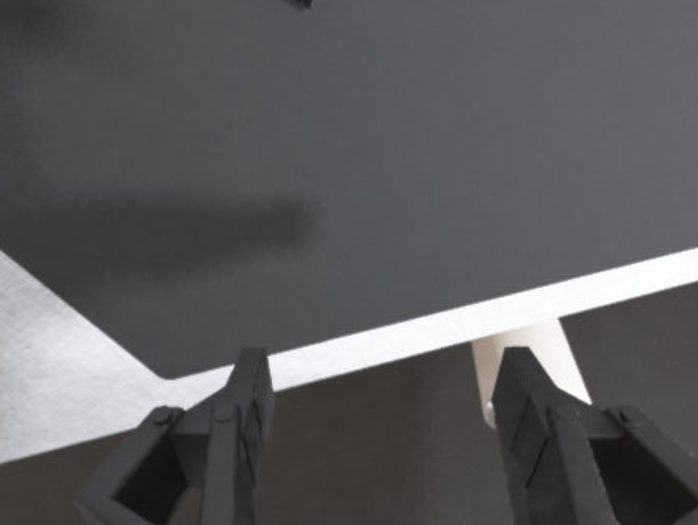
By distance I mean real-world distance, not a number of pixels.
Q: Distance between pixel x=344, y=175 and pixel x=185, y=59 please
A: About 11 cm
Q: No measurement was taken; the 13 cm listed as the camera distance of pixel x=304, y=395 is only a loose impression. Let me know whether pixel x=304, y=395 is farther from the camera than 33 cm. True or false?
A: True
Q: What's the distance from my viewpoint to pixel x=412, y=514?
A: About 50 cm
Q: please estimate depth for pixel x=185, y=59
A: About 22 cm
